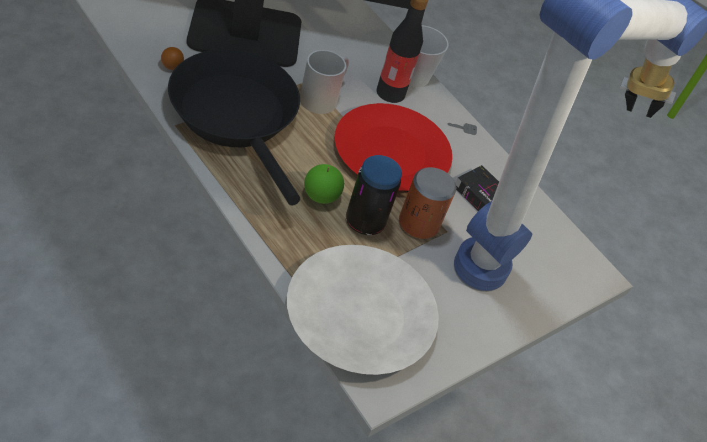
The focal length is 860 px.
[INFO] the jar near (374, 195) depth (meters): 1.39
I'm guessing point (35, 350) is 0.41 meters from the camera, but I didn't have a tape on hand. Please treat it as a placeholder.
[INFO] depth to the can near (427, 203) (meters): 1.42
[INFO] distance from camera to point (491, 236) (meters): 1.37
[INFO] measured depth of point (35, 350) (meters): 2.05
